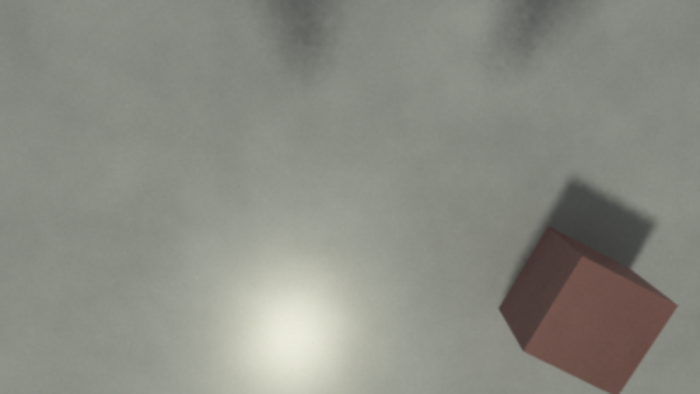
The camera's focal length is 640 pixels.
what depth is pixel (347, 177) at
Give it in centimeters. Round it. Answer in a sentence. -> Relative to the camera, pixel (347, 177) sits at a depth of 25 centimetres.
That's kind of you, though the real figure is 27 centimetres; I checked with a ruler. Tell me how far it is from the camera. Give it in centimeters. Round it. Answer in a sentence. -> The camera sees pixel (347, 177) at a depth of 27 centimetres.
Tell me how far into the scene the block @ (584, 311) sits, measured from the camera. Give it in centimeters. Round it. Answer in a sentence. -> The z-distance from the camera to the block @ (584, 311) is 24 centimetres.
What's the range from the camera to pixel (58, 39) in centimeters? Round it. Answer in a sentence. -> Pixel (58, 39) is at a depth of 26 centimetres.
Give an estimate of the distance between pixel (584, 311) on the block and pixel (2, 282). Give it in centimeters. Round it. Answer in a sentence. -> Measured point to point, pixel (584, 311) on the block and pixel (2, 282) are 24 centimetres apart.
